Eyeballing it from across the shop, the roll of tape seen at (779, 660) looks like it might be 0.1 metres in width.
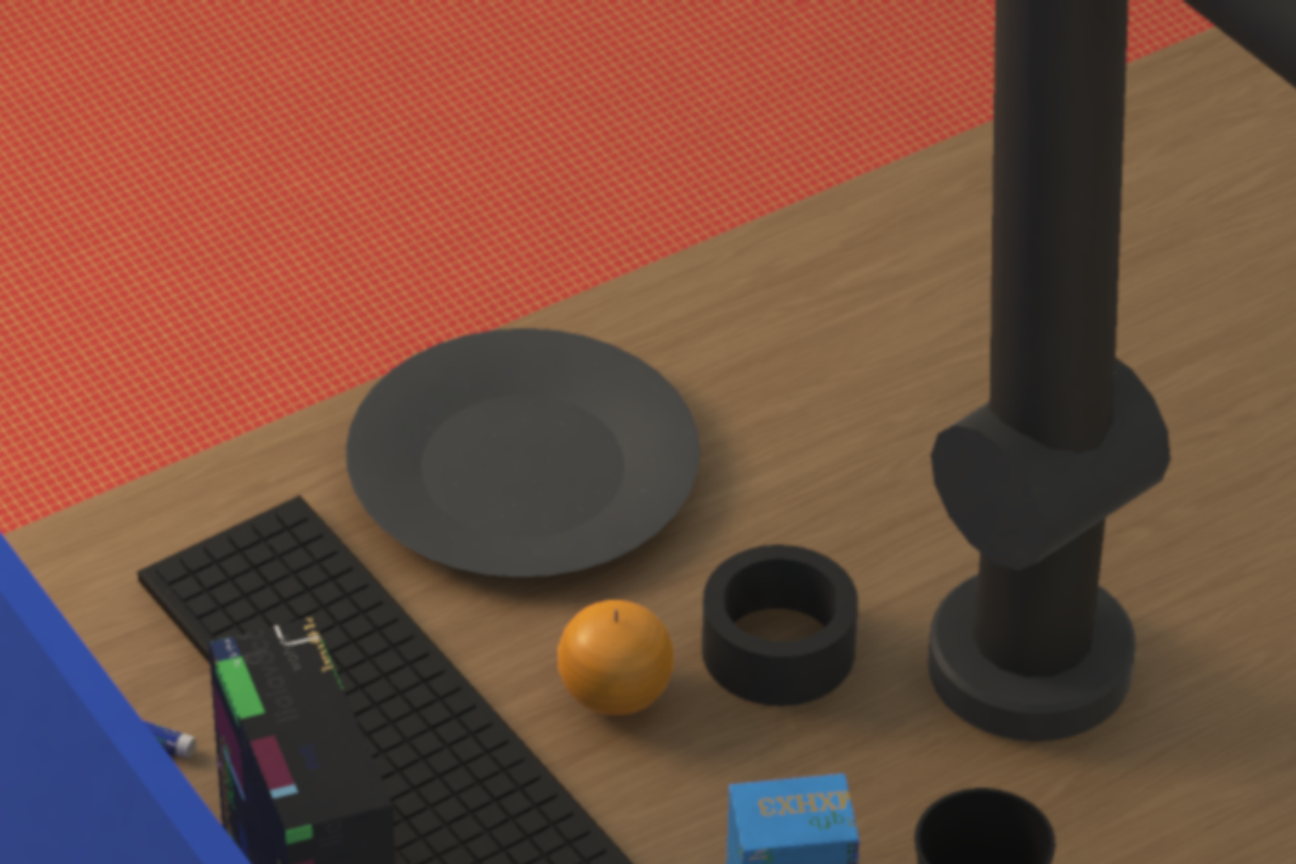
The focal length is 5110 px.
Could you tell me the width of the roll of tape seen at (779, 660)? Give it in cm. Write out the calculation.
Distance ≈ 336.2 cm
Edge pixels: (703, 622), (856, 627)
Span in the image = √((856 − 703)² + (627 − 622)²) = 153 px
True span = distance × span in the image ÷ focal length = 336.2 × 153 ÷ 5110 = 10.1 cm
